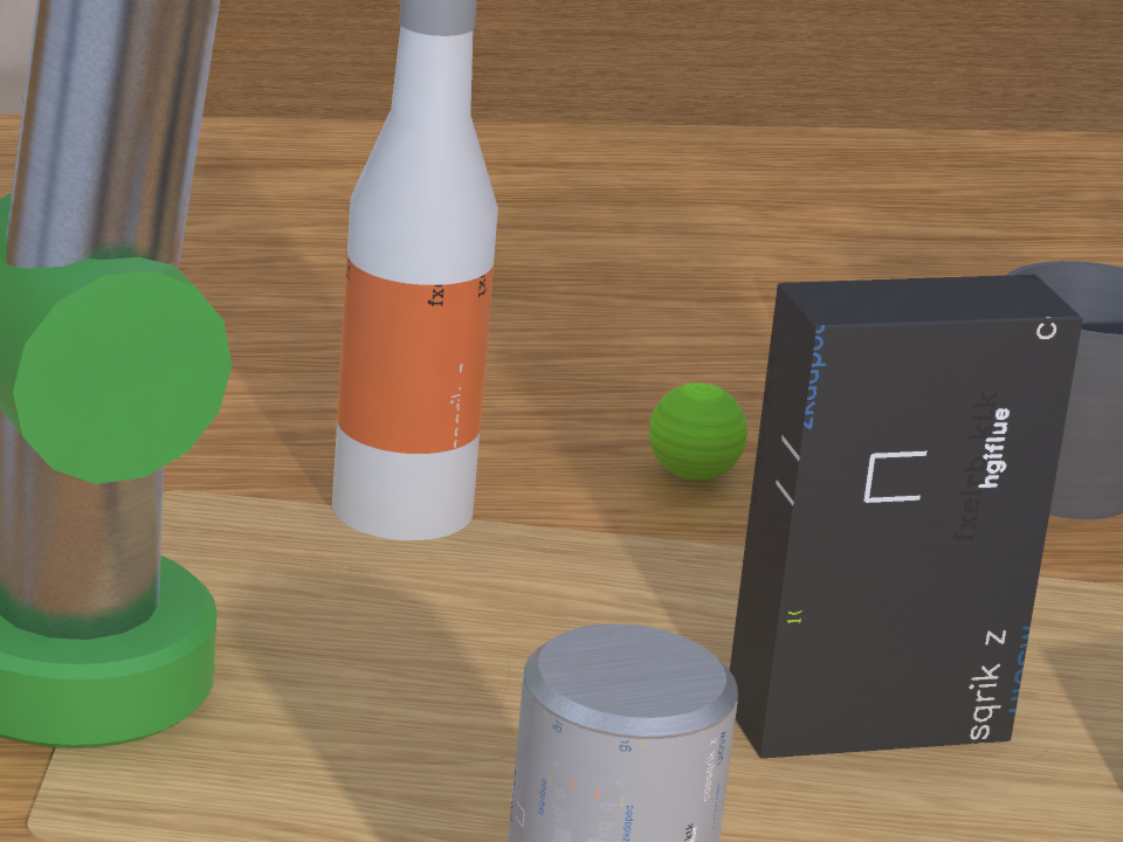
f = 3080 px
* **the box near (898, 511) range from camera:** 110.1 cm
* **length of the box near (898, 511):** 17.9 cm
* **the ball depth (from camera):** 132.3 cm
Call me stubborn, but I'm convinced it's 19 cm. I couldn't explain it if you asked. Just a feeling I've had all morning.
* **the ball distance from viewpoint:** 132.3 cm
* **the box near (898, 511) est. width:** 10.7 cm
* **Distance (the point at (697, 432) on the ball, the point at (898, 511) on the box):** 22.9 cm
